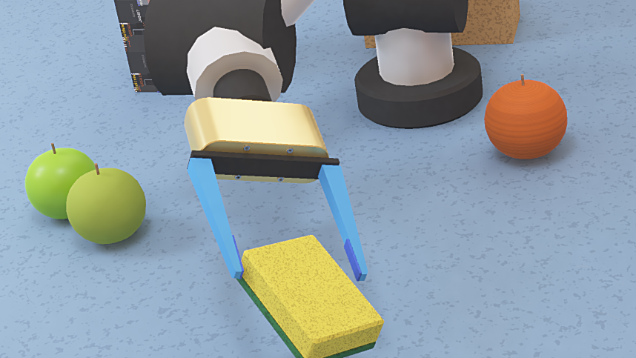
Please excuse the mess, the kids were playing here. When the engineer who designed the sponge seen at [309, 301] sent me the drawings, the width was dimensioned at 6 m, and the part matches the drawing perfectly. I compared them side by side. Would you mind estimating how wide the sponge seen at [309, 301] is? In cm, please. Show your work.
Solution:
6 m can't be right, so I'll go by the picture.
Depth ≈ 89.3 cm
Opposite edges: (273, 326), (344, 273)
Span in pixels = sqrt((344 - 273)^2 + (326 - 273)^2) = 89 px
Focal length ≈ 1330 px
True span = depth * span in pixels / focal length = 89.3 * 89 / 1330 = 6.0 cm
